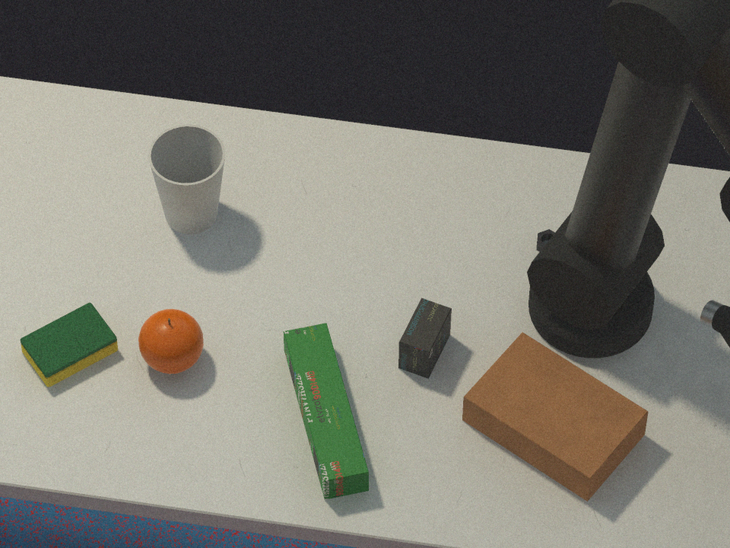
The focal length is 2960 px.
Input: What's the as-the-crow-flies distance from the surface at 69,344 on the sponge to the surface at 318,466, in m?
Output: 0.33 metres.
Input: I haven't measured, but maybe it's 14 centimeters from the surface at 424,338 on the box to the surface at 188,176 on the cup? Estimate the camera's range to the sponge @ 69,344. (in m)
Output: 3.36 metres.
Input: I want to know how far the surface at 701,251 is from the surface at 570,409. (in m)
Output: 0.31 metres.
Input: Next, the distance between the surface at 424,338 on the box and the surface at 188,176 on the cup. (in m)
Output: 0.37 metres.
